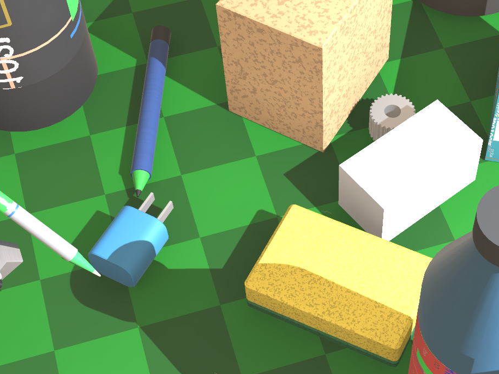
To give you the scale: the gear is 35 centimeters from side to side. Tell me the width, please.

I think there's been a mix-up: it looks like 2.7 centimeters, not 35 centimeters.

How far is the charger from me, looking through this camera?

57.9 centimeters

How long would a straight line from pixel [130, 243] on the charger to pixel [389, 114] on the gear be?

17.7 centimeters

